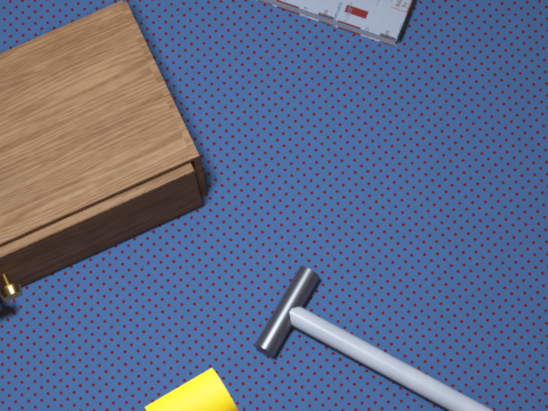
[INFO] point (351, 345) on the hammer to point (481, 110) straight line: 0.3 m
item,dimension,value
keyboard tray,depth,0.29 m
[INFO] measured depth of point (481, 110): 2.9 m
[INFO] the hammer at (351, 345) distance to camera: 2.8 m
